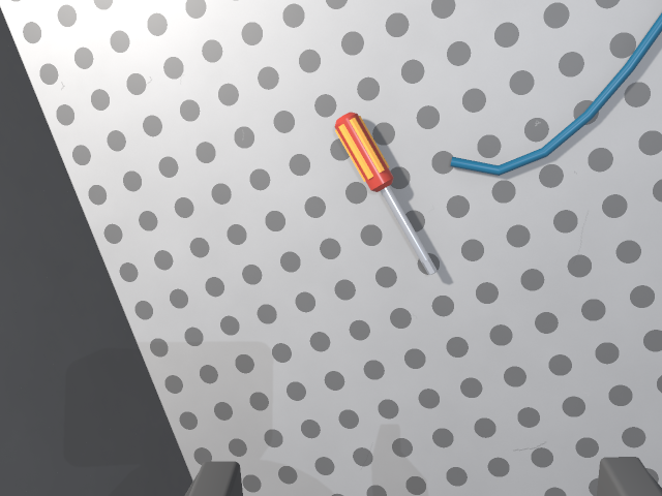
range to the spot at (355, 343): 43 cm
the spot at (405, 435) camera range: 44 cm
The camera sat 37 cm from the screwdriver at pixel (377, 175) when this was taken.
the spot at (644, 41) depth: 33 cm
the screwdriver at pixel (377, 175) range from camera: 37 cm
